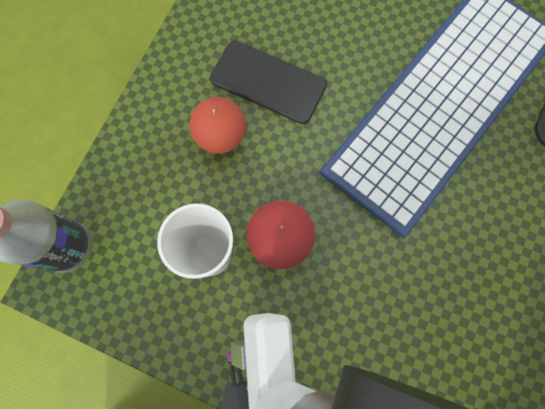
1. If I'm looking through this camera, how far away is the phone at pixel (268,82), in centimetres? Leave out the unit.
56.8
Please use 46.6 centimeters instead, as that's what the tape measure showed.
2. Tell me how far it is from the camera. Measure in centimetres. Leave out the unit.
46.6
